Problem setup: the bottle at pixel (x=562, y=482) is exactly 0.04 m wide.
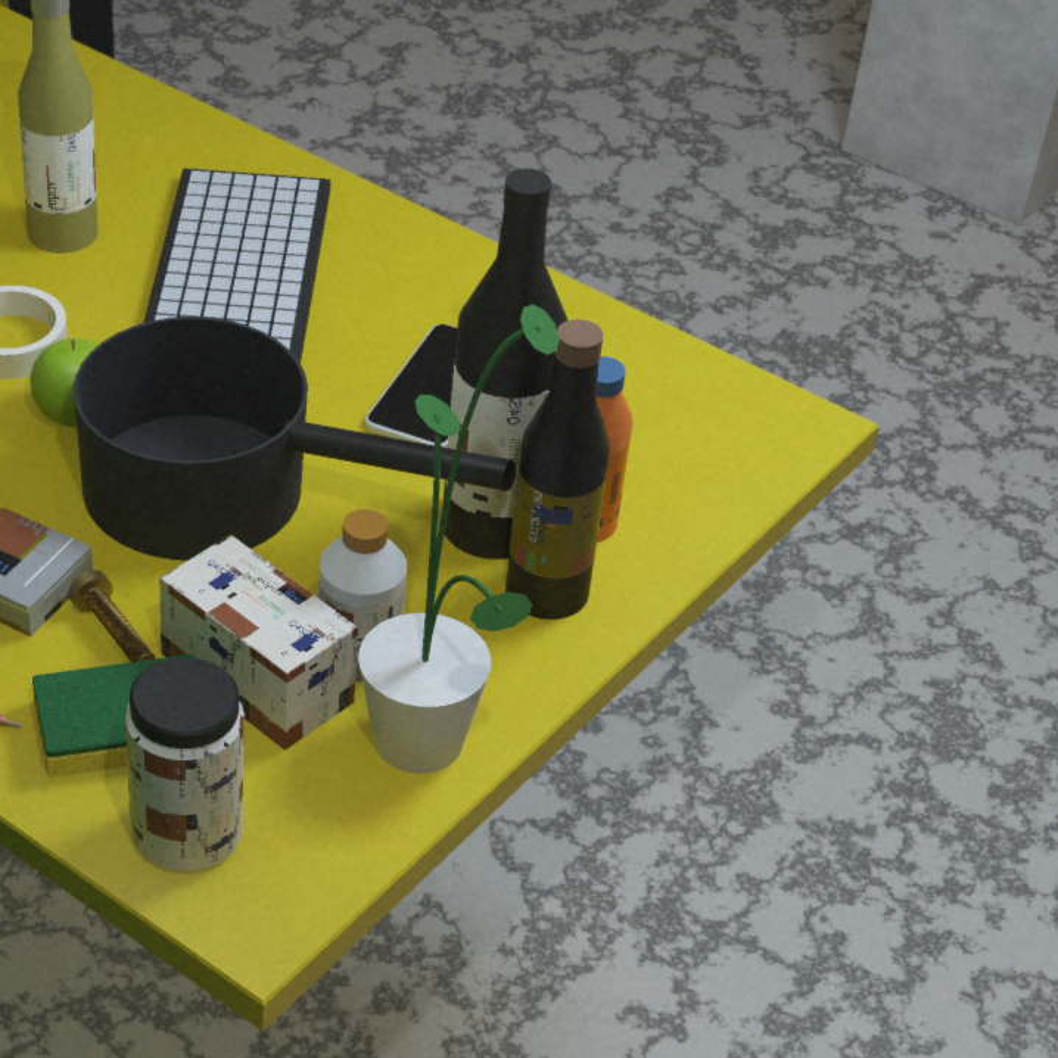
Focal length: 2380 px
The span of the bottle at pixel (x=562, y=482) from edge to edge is 0.04 m.
